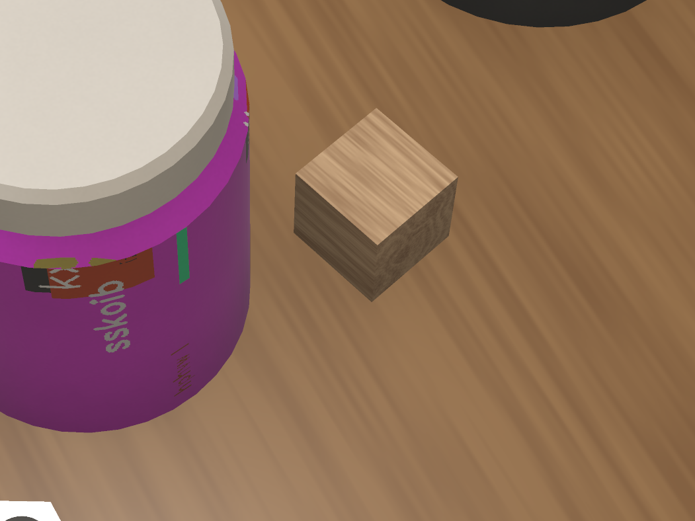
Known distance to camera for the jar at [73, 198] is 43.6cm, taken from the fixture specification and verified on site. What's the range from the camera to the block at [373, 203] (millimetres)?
536 mm
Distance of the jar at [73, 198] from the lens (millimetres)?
436 mm
